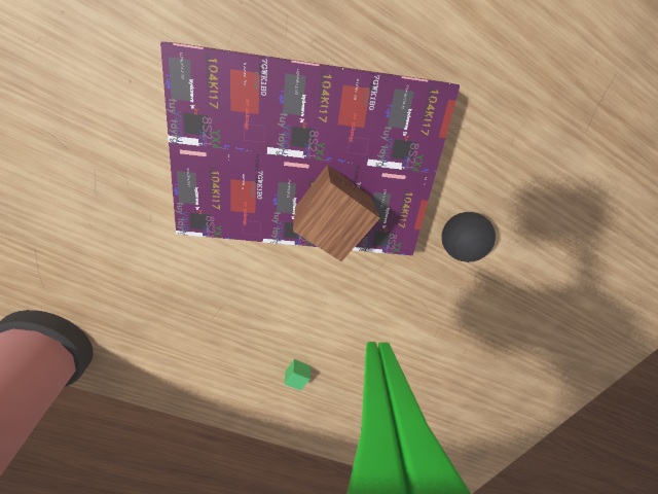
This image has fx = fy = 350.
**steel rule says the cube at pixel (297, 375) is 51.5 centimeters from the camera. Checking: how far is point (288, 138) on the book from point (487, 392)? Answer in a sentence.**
It comes to 53.1 centimeters.

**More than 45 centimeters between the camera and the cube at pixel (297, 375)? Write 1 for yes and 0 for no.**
1

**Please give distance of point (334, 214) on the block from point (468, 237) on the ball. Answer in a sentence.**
I get 16.5 centimeters.

